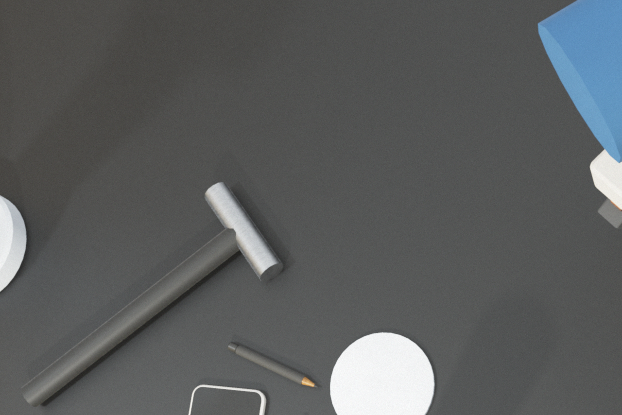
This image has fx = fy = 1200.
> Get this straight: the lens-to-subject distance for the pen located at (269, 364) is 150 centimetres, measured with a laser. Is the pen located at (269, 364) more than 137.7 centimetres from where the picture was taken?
Yep
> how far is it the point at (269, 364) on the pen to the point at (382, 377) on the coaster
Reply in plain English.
Measured point to point, the point at (269, 364) on the pen and the point at (382, 377) on the coaster are 14.5 centimetres apart.
